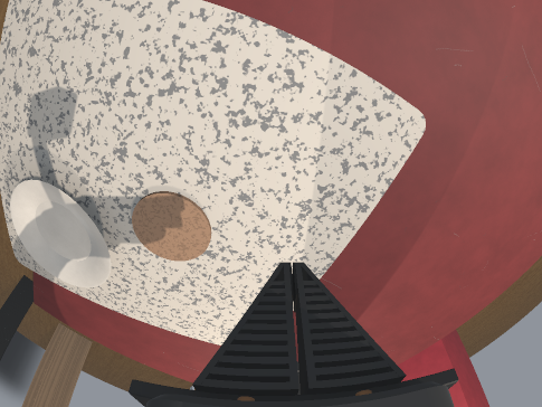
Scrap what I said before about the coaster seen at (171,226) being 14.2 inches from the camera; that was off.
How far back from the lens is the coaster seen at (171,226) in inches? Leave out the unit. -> 10.2
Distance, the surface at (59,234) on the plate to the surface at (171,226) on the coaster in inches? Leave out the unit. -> 6.6
